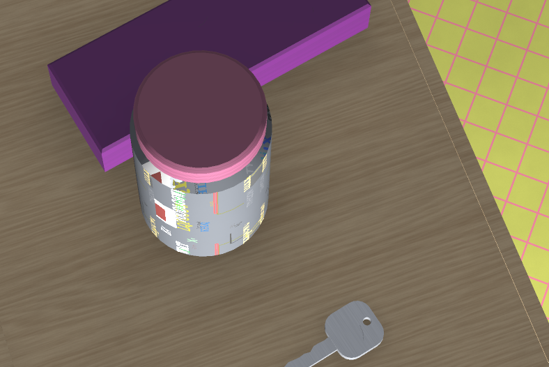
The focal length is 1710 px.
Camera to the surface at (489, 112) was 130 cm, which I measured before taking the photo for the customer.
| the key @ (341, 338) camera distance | 69.8 cm. |
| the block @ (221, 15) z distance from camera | 72.5 cm. |
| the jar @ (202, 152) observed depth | 62.4 cm. |
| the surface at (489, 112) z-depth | 130 cm. |
